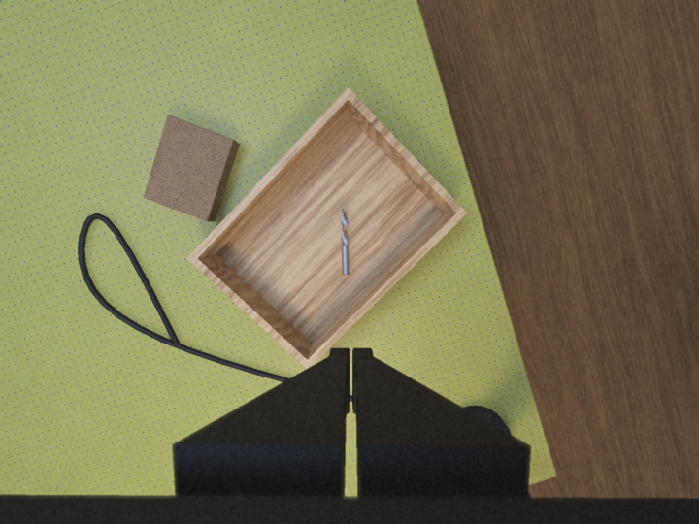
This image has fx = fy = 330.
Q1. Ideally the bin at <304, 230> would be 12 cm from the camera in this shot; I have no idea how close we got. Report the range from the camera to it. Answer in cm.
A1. ~39.4 centimetres

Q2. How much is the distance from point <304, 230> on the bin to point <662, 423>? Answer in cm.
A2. ~171.3 centimetres

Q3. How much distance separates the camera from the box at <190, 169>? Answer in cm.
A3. ~36.4 centimetres

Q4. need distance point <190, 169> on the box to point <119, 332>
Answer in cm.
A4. ~22.5 centimetres

